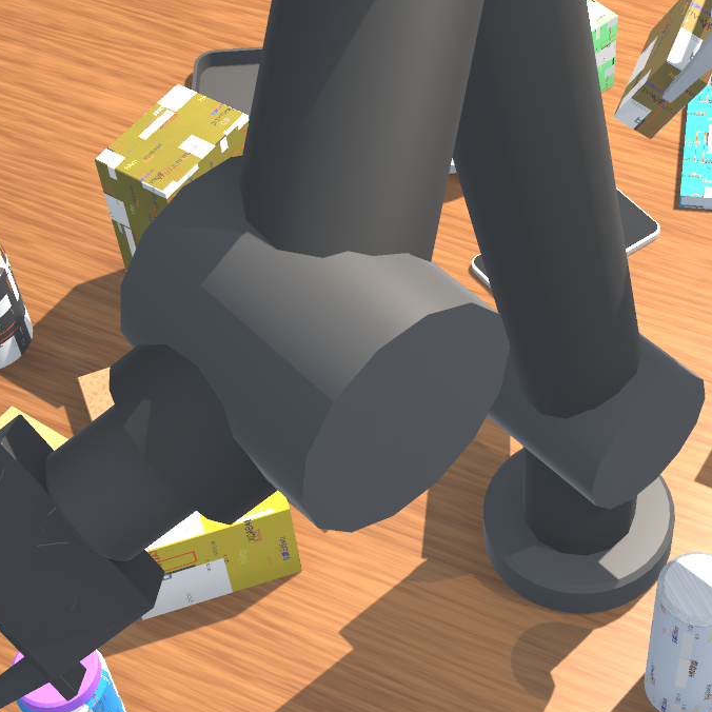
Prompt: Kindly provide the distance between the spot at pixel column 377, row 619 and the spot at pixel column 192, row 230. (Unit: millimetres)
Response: approximately 582 mm

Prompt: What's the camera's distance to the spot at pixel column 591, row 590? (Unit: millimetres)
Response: approximately 1084 mm

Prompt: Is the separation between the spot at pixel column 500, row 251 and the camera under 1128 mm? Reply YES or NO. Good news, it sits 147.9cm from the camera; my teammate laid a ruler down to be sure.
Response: NO

